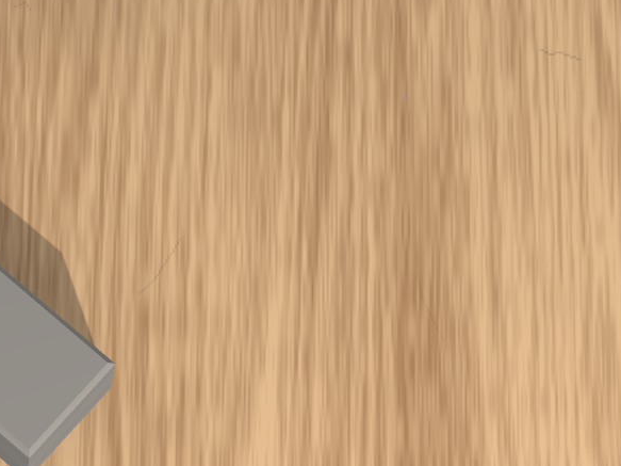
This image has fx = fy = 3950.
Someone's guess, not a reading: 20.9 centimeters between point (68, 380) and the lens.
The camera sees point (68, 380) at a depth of 84.9 centimeters.
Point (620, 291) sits 89.1 centimeters from the camera.
